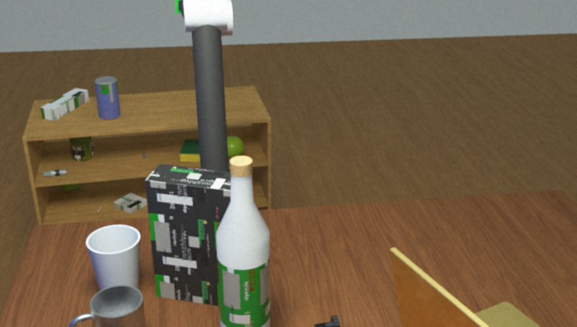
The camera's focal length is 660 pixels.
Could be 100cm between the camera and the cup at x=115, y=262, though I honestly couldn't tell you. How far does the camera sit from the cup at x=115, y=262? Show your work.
True size ≈ 7.4 cm
Edges: (90, 258), (138, 256)
Size in pixels = √((138 - 90)² + (258 - 256)²) = 48 px
Depth = focal length · true size / size in pixels = 660 · 7.4 / 48 = 101.8 cm
